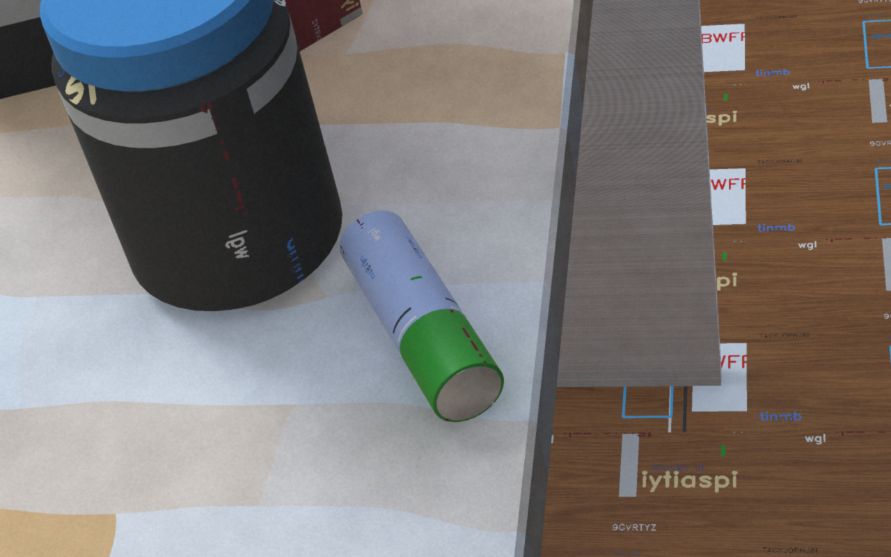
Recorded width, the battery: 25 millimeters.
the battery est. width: 25 millimeters.
